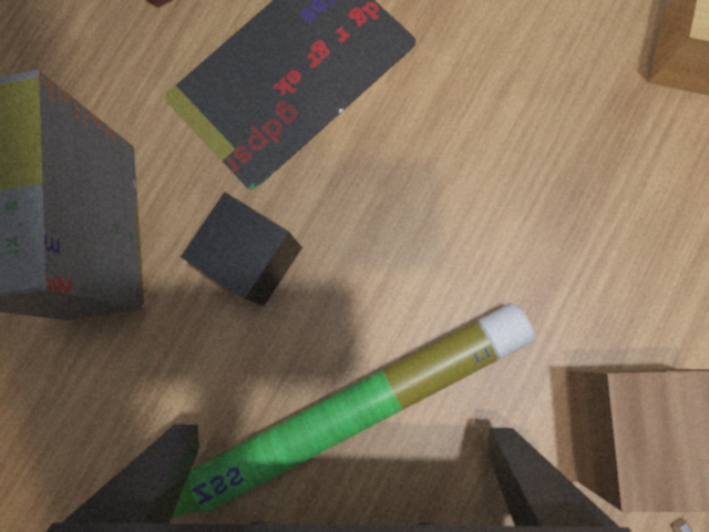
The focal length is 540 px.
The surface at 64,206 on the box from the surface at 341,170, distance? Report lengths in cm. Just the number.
9.2
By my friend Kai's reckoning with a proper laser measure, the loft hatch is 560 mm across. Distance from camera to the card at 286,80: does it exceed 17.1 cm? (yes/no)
Yes
